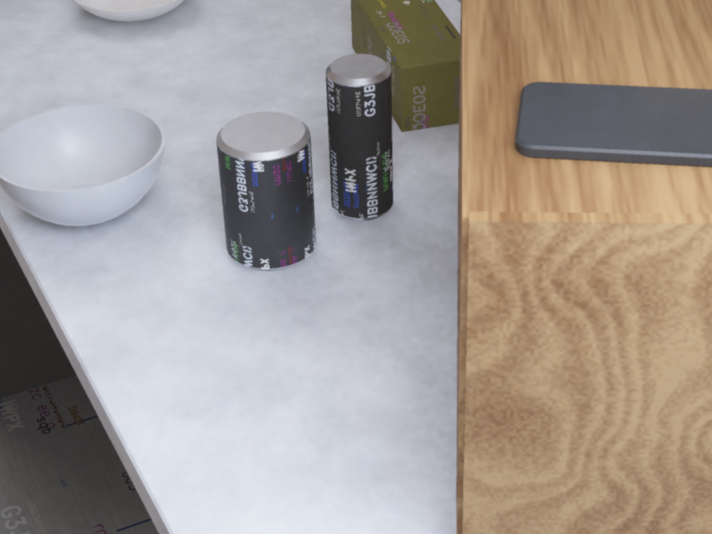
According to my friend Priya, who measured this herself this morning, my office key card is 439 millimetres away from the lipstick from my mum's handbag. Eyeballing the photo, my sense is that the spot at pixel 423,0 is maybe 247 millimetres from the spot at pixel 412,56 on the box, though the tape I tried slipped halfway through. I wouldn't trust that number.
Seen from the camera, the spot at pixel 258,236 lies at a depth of 1118 millimetres.
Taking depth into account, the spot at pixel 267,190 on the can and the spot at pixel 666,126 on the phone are 397 millimetres apart.
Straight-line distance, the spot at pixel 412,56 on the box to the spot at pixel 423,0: 125 millimetres.
